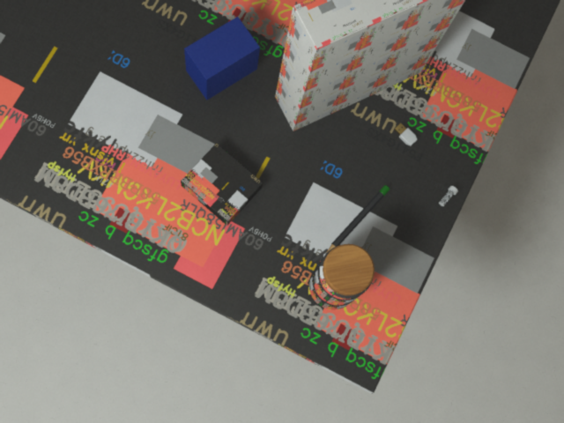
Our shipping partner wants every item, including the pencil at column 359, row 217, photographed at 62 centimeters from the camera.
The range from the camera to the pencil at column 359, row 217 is 113.6 centimeters.
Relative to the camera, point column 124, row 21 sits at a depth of 118.1 centimeters.
